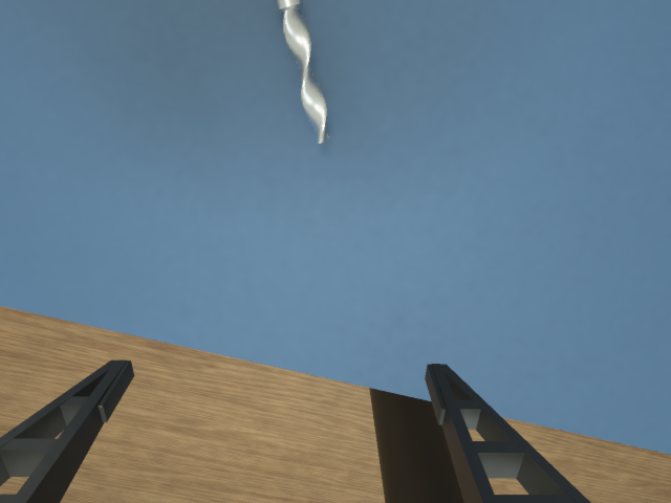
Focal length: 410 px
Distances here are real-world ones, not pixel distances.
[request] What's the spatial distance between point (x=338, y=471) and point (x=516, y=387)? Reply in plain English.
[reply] As the crow flies, point (x=338, y=471) to point (x=516, y=387) is 105.9 centimeters.
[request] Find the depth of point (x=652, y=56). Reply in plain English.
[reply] Relative to the camera, point (x=652, y=56) sits at a depth of 14.9 centimeters.
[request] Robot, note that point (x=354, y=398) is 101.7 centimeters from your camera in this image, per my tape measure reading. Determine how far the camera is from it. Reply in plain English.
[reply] The depth of point (x=354, y=398) is 101.7 centimeters.
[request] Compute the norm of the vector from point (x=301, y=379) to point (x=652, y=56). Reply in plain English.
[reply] The 3D distance between point (x=301, y=379) and point (x=652, y=56) comes to 94 centimeters.
